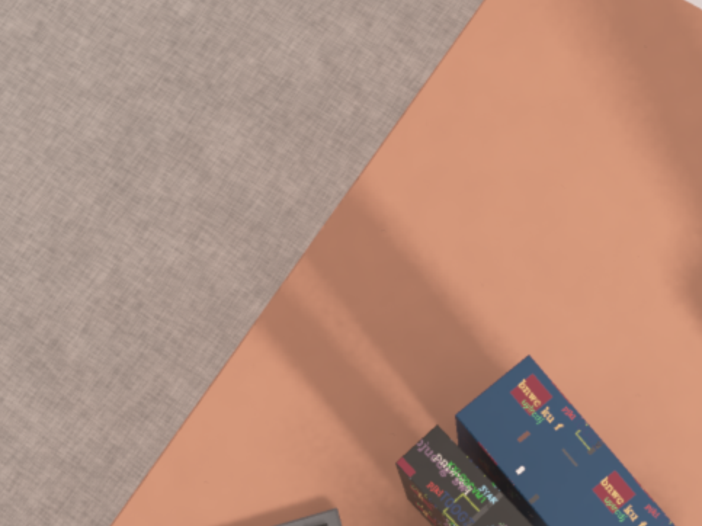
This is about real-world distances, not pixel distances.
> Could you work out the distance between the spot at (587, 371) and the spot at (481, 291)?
~10 cm
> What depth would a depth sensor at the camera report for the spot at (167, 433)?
~202 cm
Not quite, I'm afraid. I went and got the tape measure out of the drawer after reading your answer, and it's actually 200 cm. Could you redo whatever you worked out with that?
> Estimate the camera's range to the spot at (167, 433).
200 cm
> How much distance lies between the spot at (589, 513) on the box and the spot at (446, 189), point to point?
~33 cm
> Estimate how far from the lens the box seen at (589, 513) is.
~118 cm
